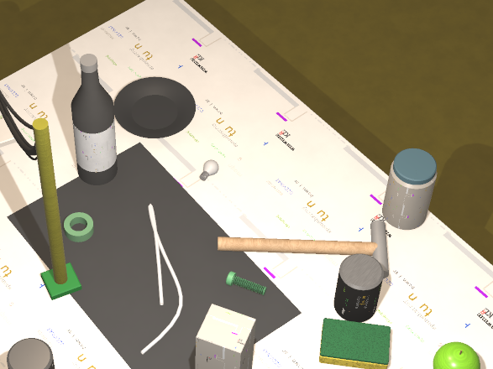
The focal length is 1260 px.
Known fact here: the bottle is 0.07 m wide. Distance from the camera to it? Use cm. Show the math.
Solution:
Physical size = 7.0 cm (from the question)
Opposite edges: (72, 121), (113, 117)
Size in the image = sqrt((113 - 72)**2 + (121 - 117)**2) = 41 px
Distance from the camera = focal length * physical size / size in the image = 1260 * 7.0 / 41 = 215.1 cm
